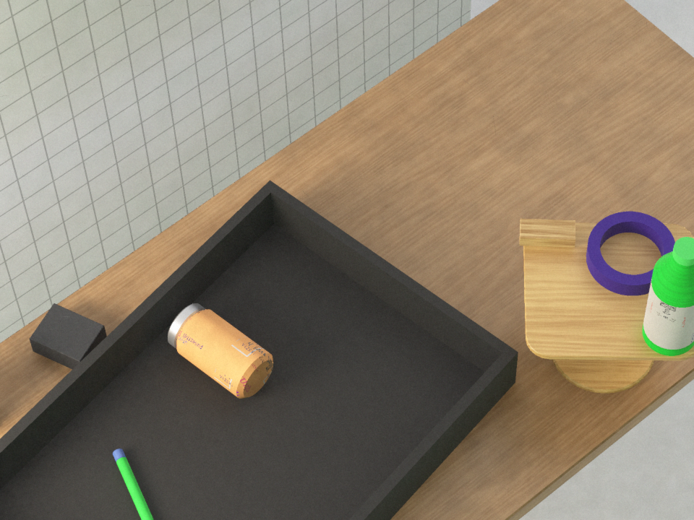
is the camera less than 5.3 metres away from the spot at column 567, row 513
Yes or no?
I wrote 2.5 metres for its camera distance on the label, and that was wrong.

Yes.

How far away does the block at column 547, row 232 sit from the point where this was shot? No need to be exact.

2.5 metres.

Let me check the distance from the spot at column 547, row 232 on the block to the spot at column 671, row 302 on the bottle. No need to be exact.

0.2 metres.

